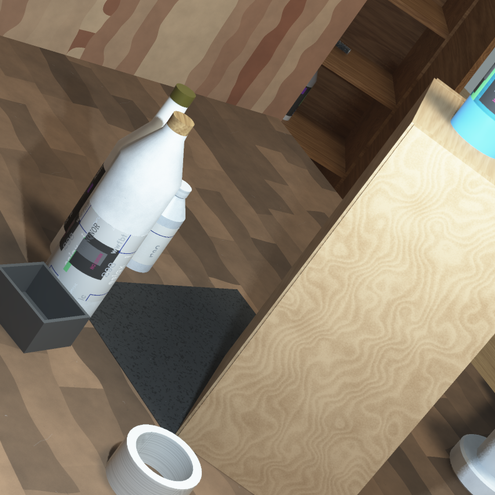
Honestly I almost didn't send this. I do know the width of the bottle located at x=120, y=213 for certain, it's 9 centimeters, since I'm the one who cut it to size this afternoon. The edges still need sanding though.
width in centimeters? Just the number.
9

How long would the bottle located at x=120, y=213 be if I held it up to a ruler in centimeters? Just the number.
29

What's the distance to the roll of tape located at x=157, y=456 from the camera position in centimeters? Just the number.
156

